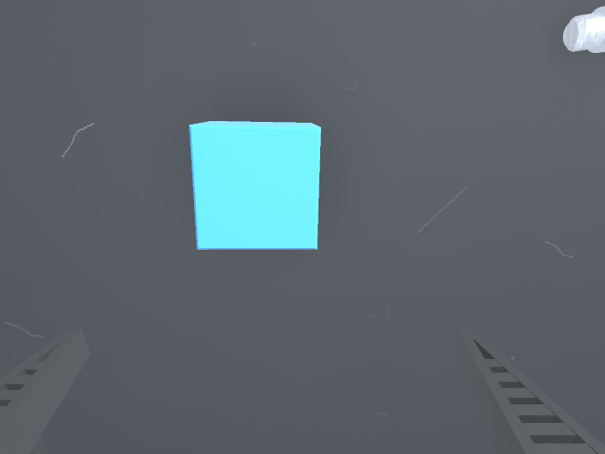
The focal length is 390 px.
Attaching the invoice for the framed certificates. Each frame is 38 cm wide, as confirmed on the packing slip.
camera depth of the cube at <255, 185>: 16.1 cm
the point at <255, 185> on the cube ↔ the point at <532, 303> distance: 19.6 cm
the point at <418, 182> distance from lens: 21.9 cm
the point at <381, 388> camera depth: 25.9 cm
